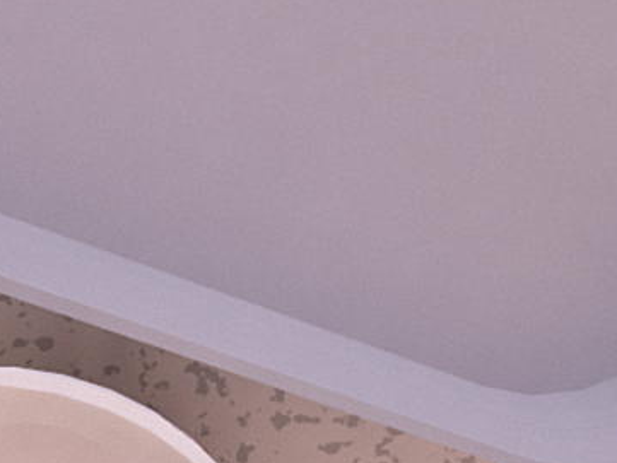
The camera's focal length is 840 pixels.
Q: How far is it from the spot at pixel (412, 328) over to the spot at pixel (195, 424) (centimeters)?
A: 5.2 centimetres
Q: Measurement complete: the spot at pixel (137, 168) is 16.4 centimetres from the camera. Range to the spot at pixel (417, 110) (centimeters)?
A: 16.7 centimetres
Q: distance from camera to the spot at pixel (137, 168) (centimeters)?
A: 16.4 centimetres
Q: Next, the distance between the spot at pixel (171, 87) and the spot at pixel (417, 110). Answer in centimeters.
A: 4.8 centimetres
